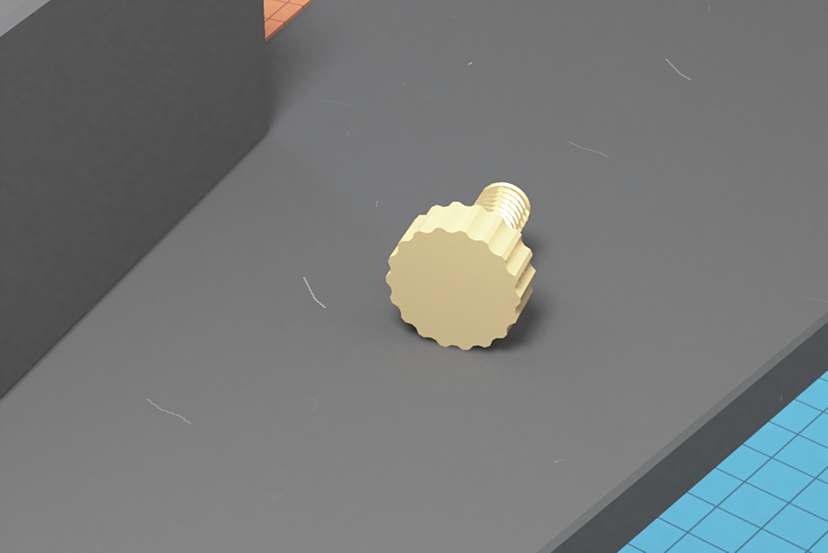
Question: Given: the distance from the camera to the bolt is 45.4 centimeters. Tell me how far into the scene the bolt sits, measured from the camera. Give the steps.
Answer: Distance from the camera ≈ 45.4 cm (your figure)
So the depth is 45.4 cm.
